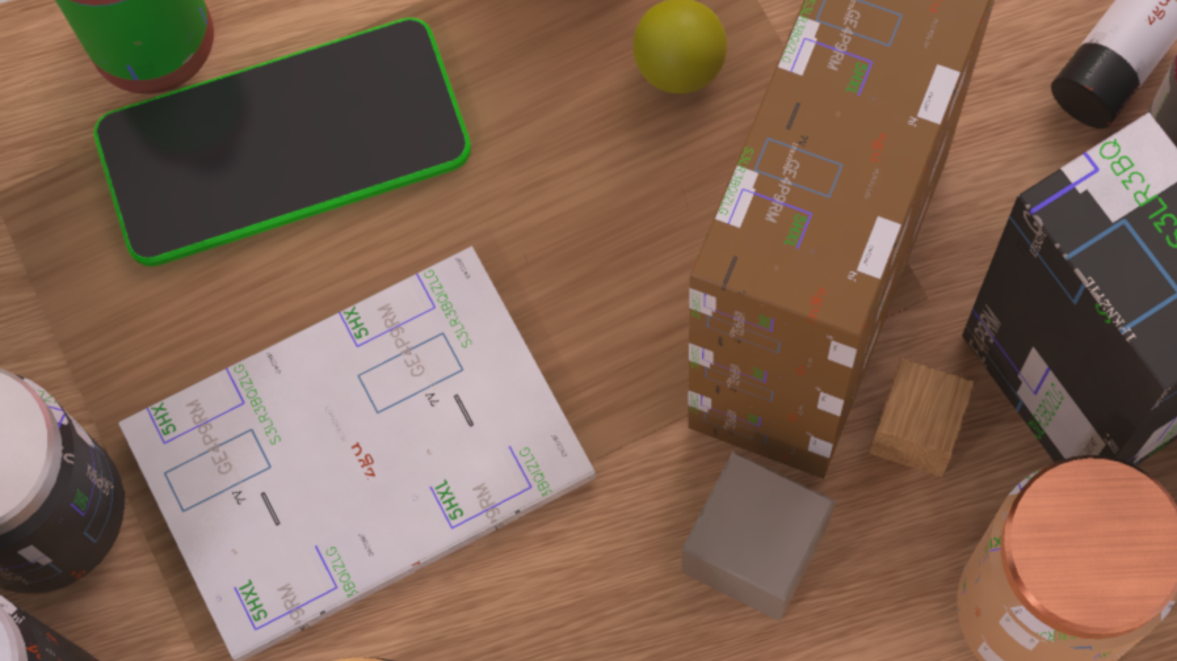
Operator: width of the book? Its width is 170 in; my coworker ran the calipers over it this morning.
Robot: That 170 in doesn't fit this picture. I'd estimate 4.7 in.
